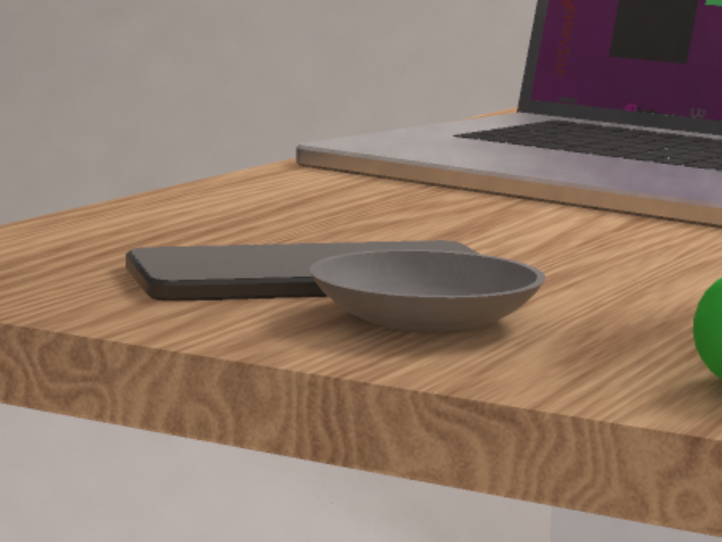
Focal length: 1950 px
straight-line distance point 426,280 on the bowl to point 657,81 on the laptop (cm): 50
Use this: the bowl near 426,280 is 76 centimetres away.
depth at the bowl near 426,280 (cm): 76
